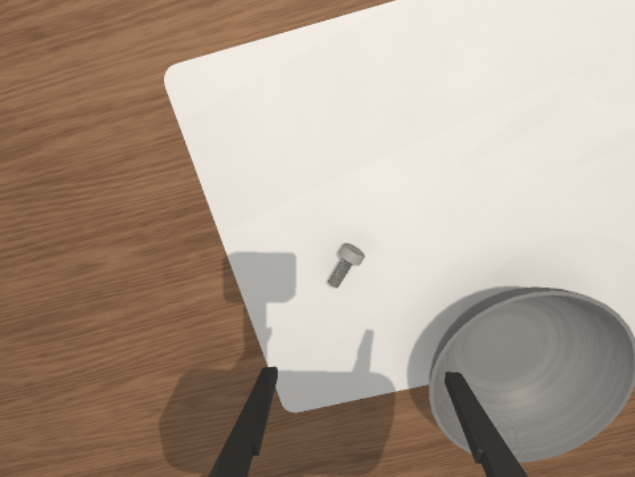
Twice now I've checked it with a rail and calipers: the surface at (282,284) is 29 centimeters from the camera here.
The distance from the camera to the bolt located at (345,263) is 27 centimeters.
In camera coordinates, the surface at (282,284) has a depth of 29 centimeters.
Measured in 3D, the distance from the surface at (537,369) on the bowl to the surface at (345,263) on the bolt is 18.9 centimeters.
